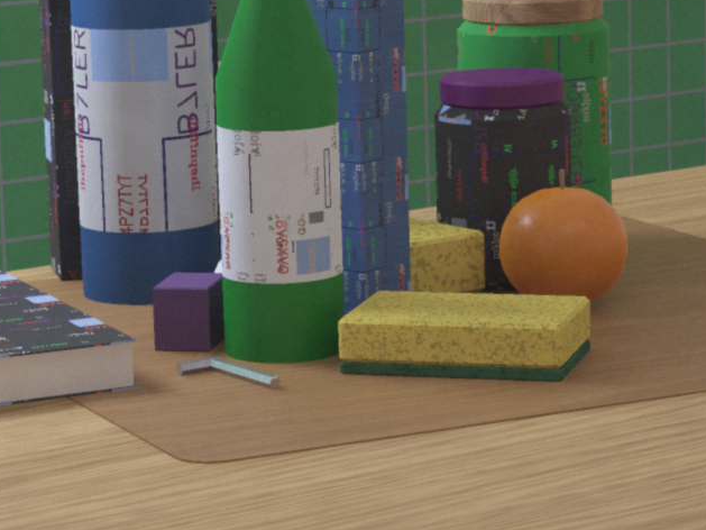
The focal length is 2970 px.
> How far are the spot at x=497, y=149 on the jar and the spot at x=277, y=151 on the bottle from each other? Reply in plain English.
A straight line from the spot at x=497, y=149 on the jar to the spot at x=277, y=151 on the bottle would be 0.2m long.
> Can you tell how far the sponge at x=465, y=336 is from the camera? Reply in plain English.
The sponge at x=465, y=336 sits 1.41m from the camera.
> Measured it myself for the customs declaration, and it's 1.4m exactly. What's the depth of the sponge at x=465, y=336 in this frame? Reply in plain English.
In camera coordinates, the sponge at x=465, y=336 has a depth of 1.4m.
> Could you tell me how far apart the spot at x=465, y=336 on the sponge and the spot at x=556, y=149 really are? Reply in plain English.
In the real scene, the spot at x=465, y=336 on the sponge and the spot at x=556, y=149 are separated by 0.23m, point to point.
